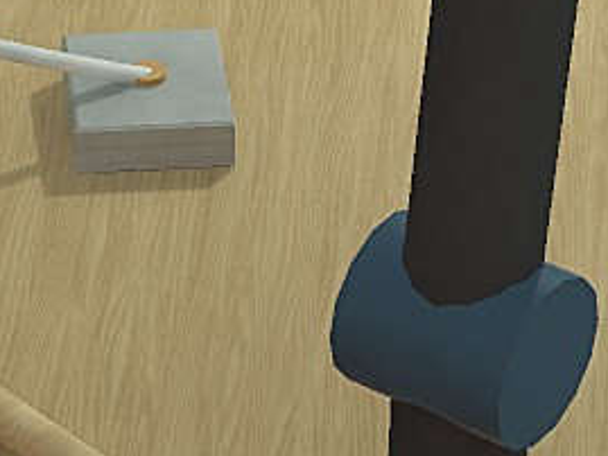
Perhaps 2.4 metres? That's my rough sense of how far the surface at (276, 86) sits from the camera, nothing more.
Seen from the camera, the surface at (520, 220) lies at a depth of 2.2 metres.
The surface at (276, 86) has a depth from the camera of 2.8 metres.
